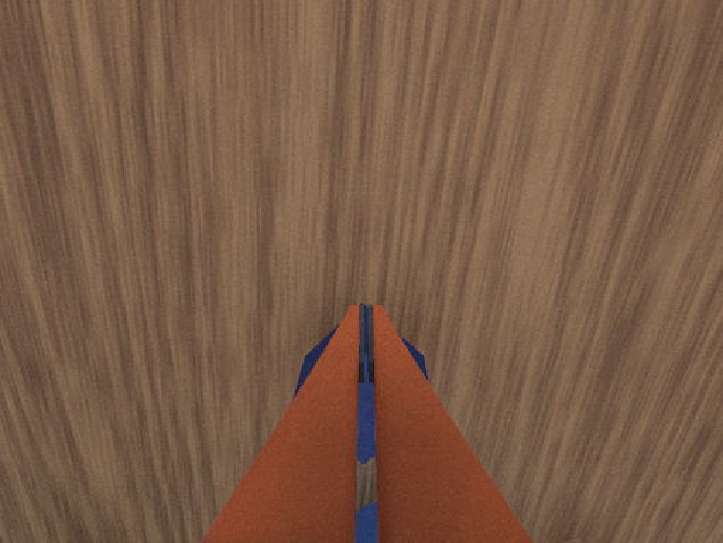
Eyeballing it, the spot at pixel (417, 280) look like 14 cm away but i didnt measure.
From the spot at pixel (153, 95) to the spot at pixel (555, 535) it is 25.7 cm.
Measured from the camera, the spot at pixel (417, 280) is 15.7 cm away.
